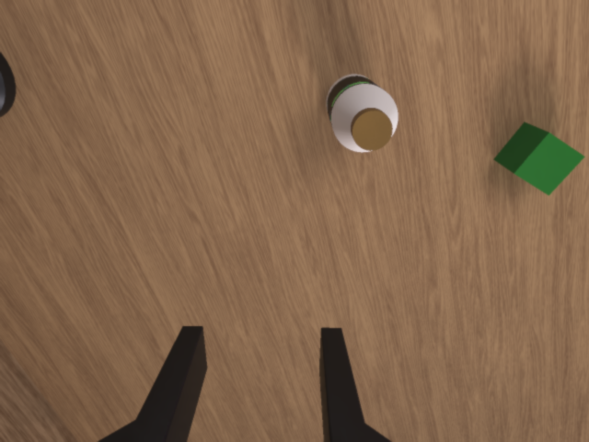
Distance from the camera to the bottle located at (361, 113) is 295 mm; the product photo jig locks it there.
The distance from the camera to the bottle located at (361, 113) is 295 mm.
